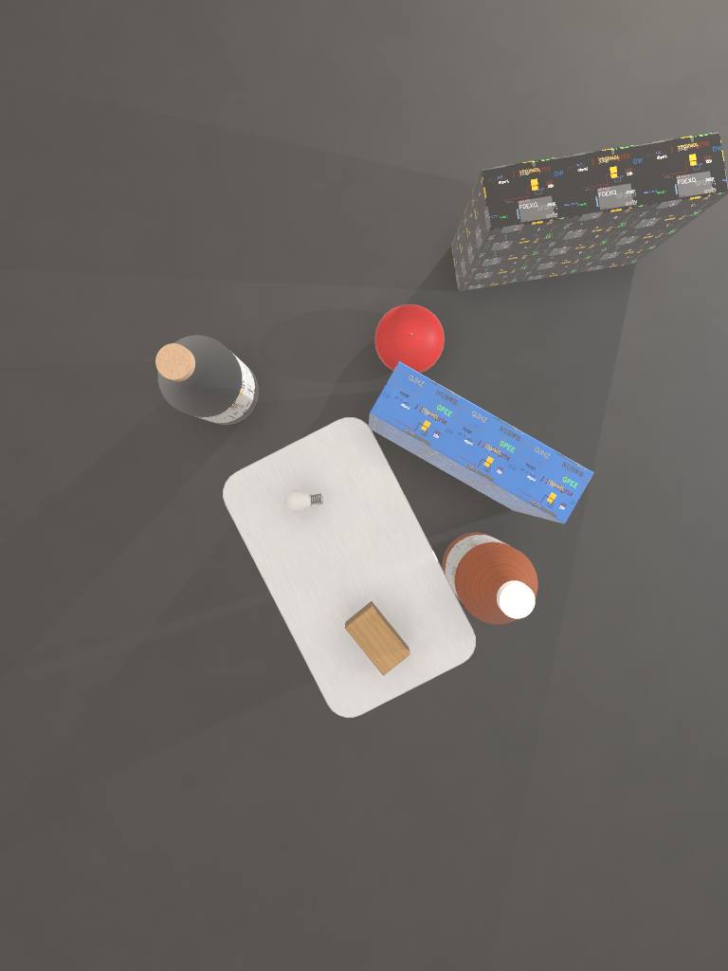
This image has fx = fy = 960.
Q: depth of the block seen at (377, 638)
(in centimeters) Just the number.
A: 90.1
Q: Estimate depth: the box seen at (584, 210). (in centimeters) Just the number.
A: 81.9
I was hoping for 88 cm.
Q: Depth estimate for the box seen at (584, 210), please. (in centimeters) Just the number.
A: 81.9
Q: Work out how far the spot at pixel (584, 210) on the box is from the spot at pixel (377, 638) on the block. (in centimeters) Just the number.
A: 42.3
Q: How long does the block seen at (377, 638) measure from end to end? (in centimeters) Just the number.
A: 6.1
